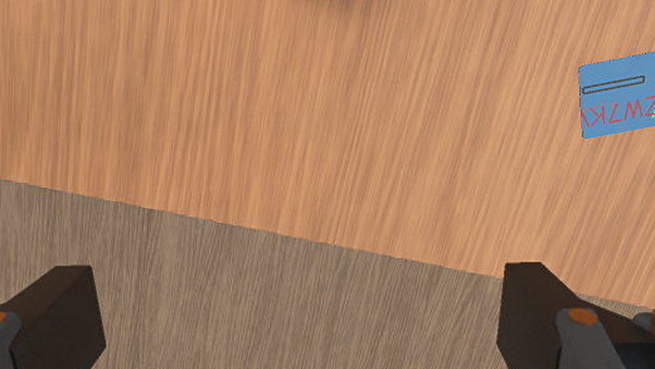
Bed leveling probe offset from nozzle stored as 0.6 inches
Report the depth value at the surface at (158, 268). 51.8 inches
